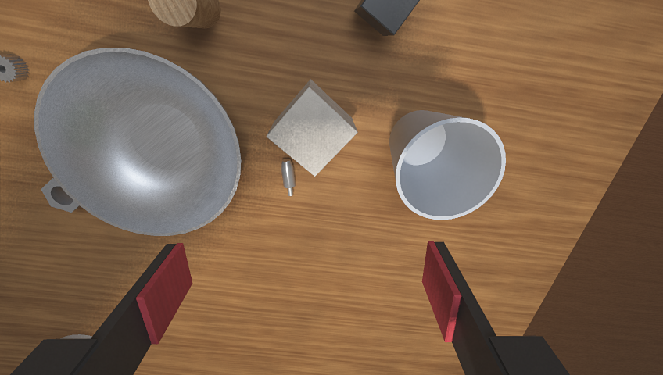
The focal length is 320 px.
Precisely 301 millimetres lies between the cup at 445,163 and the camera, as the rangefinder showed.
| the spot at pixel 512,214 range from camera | 352 millimetres |
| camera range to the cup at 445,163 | 301 millimetres |
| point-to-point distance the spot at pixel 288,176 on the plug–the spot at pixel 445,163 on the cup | 150 millimetres |
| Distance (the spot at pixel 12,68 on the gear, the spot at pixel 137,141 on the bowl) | 103 millimetres |
